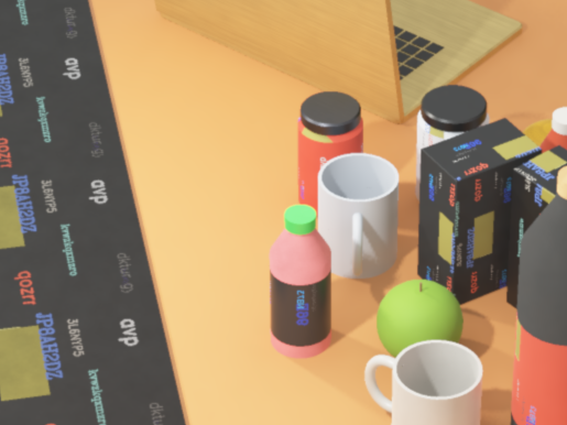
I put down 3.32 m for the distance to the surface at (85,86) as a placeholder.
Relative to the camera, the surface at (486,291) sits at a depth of 2.65 m.
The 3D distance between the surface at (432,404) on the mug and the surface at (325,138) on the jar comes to 0.39 m.
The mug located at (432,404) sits 2.4 m from the camera.
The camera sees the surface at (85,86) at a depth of 4.45 m.
